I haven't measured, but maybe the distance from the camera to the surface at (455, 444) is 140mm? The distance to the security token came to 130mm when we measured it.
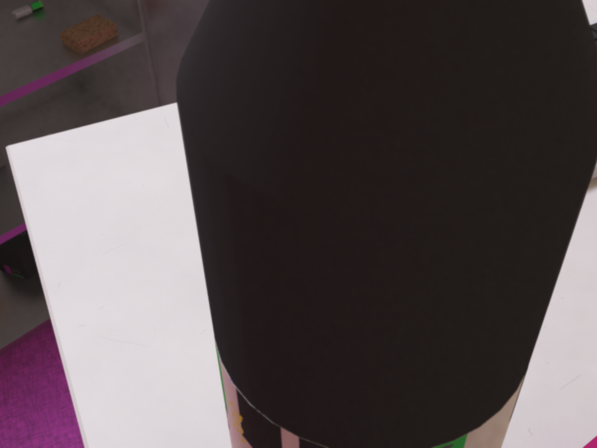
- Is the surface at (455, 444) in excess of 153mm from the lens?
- yes
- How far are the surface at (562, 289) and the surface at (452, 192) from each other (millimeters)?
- 317mm
